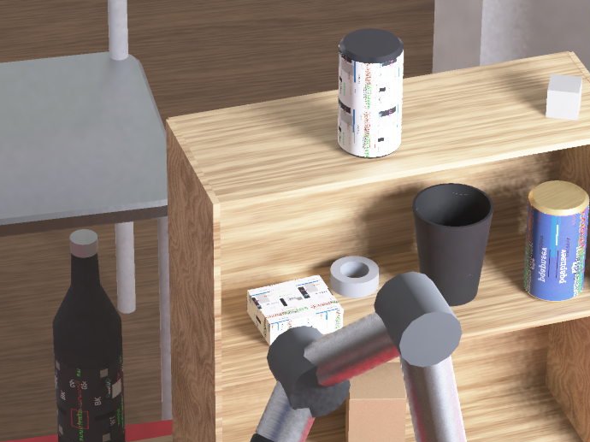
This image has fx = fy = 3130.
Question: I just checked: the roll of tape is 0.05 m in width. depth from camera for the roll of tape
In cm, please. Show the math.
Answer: Real size = 5.0 cm (as stated)
Opposite edges: (330, 276), (378, 276)
Size in the image = 378 − 330 = 48 px
Distance from the camera = focal length × real size / size in the image = 3130 × 5.0 / 48 = 326.0 cm
